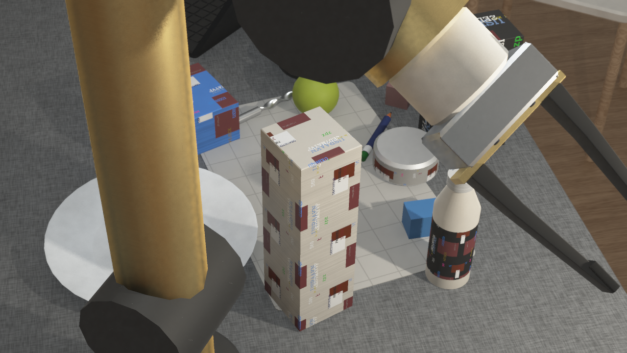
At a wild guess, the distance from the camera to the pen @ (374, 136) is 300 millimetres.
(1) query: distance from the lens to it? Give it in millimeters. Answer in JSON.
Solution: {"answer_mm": 1311}
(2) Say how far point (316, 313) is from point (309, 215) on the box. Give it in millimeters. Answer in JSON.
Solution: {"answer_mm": 150}
